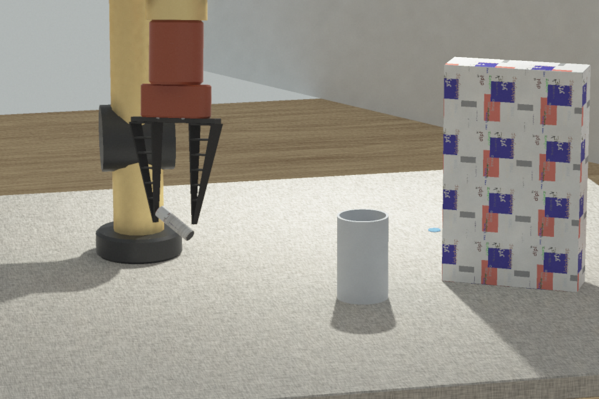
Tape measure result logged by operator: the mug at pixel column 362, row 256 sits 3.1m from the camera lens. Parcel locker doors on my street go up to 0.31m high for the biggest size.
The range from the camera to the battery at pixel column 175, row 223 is 2.77m.
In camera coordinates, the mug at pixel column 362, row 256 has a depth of 3.1m.
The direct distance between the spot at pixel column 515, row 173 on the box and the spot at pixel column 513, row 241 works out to 0.09m.
